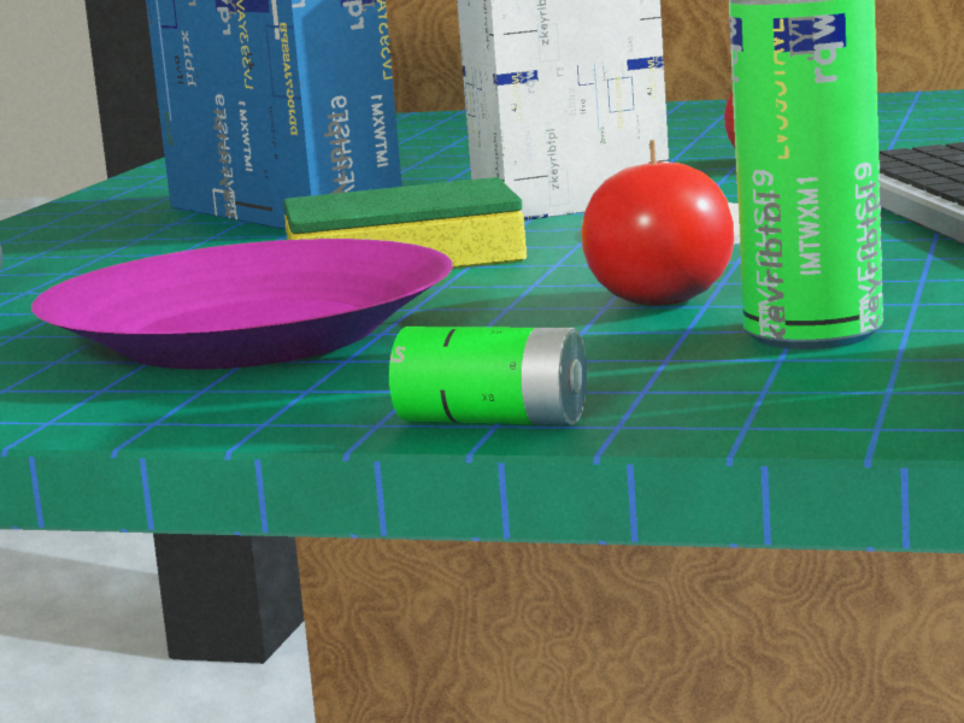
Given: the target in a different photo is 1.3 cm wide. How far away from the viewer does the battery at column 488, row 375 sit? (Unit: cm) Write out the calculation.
True size ≈ 6.7 cm
Edge pixels: (389, 374), (586, 376)
Size in pixels = √((586 − 389)² + (376 − 374)²) = 197 px
Focal length ≈ 1950 px
Distance from the camera = focal length × true size / size in pixels = 1950 × 6.7 / 197 = 66.3 cm
